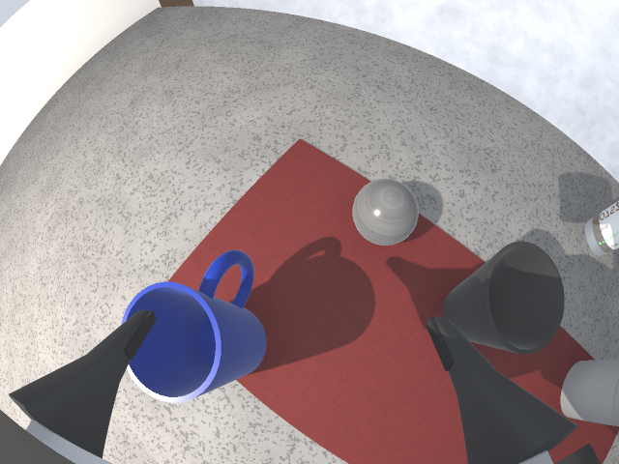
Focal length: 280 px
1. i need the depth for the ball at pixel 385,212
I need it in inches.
7.9
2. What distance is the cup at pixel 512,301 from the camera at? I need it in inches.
7.3
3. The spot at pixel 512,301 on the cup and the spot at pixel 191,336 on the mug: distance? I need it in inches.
10.8
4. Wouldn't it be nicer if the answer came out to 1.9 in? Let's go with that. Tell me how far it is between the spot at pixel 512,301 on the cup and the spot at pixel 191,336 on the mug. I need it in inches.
10.8
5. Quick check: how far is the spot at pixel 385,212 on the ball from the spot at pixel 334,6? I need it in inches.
23.1
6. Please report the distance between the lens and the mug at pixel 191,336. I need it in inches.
8.2
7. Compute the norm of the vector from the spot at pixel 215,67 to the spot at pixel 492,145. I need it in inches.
16.6
